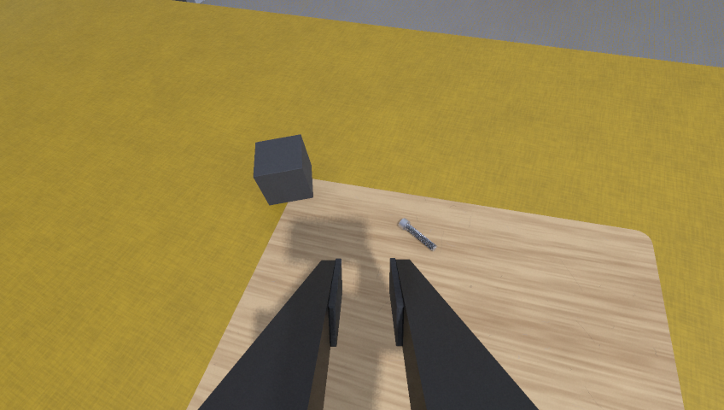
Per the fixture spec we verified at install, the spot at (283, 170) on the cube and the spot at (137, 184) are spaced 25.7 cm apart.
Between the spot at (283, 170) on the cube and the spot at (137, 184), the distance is 25.7 cm.
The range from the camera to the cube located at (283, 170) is 41.2 cm.
